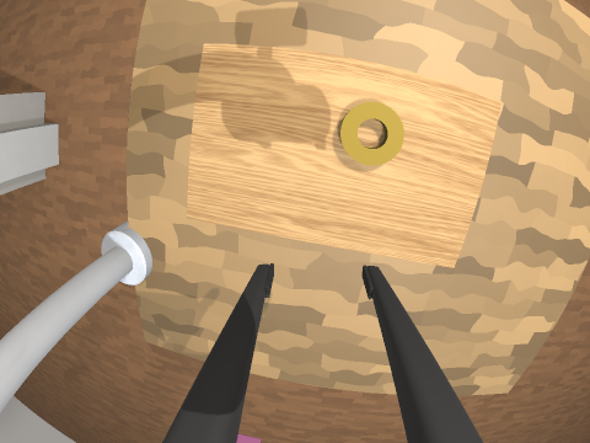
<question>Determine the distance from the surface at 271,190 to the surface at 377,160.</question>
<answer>12.6 cm</answer>
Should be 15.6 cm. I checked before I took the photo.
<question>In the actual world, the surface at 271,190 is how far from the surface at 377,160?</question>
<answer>15.6 cm</answer>
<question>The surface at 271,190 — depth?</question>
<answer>42 cm</answer>
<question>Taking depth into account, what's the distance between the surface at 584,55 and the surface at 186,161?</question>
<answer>70 cm</answer>
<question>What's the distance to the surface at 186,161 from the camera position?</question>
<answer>42.2 cm</answer>
